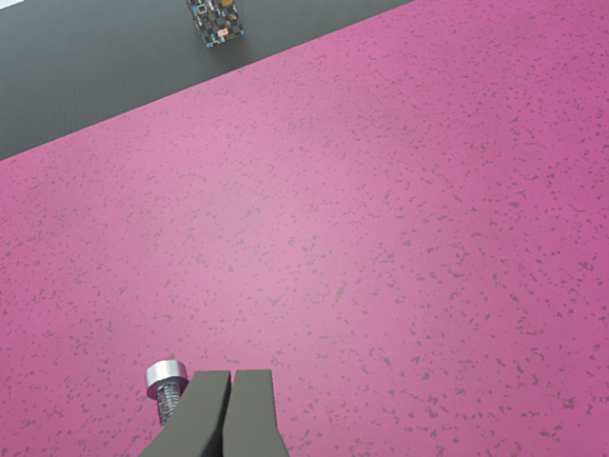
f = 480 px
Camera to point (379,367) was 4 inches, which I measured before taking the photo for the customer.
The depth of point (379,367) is 4 inches.
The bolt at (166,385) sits 4 inches from the camera.
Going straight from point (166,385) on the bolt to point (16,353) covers 2 inches.
